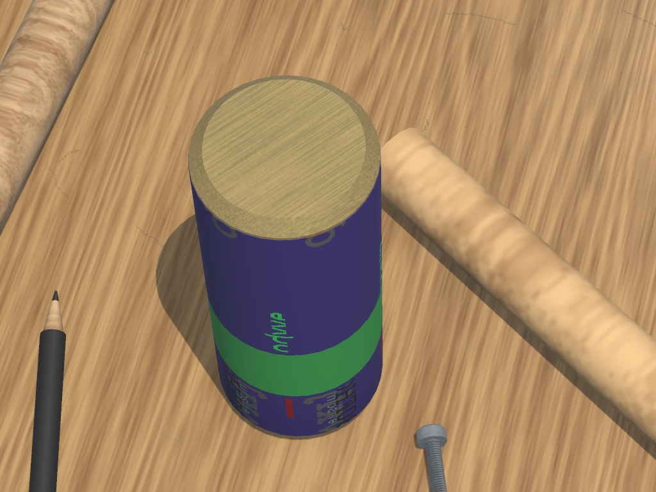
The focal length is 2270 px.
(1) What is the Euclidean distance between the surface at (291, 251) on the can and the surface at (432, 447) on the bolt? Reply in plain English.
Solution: Somewhere around 123 millimetres.
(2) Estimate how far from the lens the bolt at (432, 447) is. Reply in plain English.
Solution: The bolt at (432, 447) sits about 715 millimetres away.
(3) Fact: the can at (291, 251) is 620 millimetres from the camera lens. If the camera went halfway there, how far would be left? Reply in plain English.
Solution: That would be 310 millimetres.
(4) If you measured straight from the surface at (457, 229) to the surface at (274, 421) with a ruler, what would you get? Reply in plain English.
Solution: 88 millimetres
